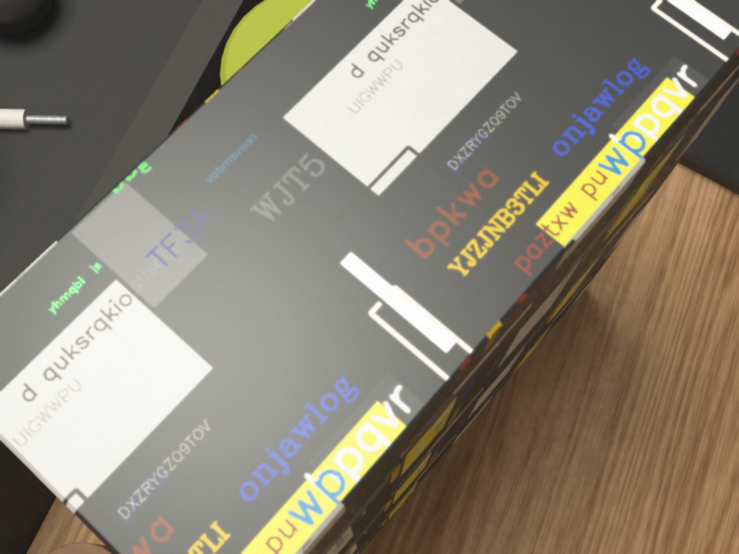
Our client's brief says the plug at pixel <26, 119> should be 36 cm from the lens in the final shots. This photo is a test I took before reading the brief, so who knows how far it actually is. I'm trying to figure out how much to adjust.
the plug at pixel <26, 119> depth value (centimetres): 40
